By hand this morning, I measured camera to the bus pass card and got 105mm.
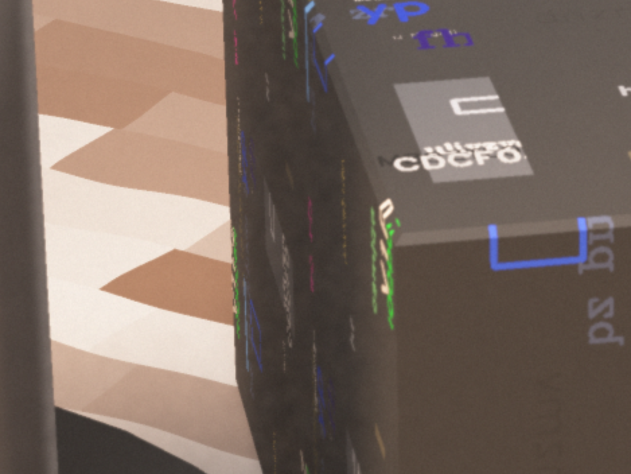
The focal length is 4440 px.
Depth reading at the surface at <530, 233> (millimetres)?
382mm
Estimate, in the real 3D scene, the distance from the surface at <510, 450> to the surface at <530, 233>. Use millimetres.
21mm
